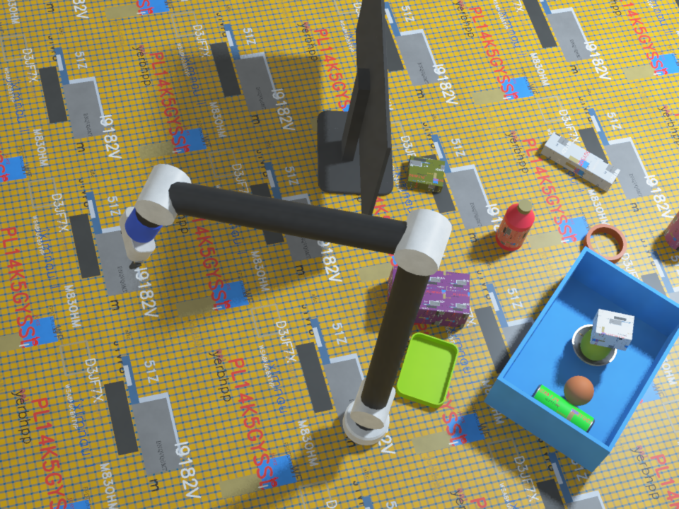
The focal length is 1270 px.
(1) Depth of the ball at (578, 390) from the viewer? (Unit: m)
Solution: 2.57
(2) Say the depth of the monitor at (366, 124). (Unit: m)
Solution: 2.68
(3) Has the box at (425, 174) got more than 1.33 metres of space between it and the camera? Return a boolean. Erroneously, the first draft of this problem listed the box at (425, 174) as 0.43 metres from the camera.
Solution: true
